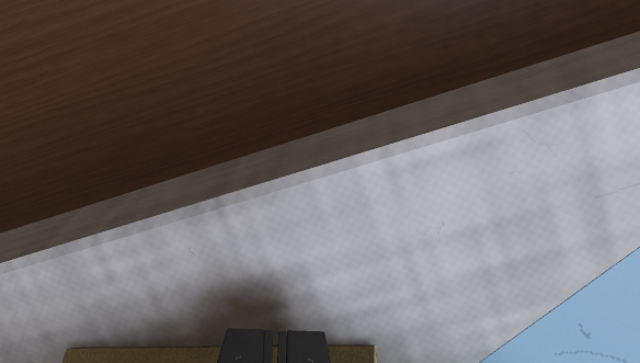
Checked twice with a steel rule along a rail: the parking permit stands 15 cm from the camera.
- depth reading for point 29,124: 107 cm
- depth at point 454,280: 15.5 cm
